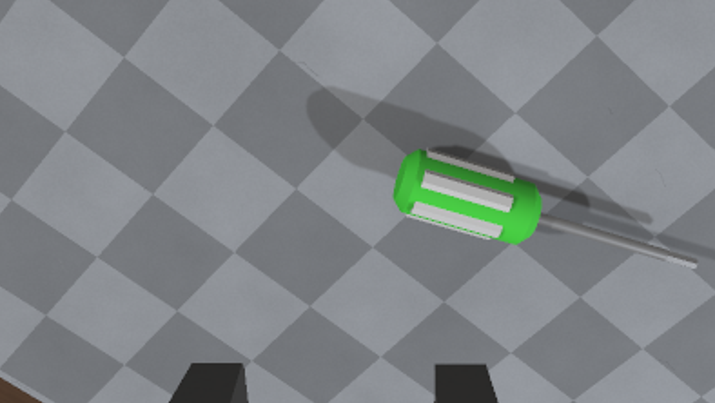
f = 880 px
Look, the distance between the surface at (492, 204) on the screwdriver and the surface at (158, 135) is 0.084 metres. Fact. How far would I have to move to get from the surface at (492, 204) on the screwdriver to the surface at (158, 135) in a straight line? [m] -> 0.084
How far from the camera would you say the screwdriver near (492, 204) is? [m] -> 0.206
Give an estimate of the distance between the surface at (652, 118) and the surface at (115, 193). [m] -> 0.136
